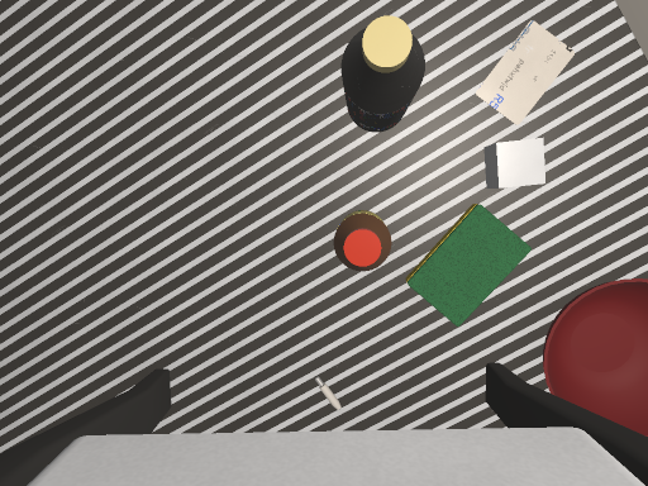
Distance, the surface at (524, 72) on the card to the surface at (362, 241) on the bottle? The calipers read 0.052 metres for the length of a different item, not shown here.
0.25 metres

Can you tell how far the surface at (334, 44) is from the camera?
0.45 metres

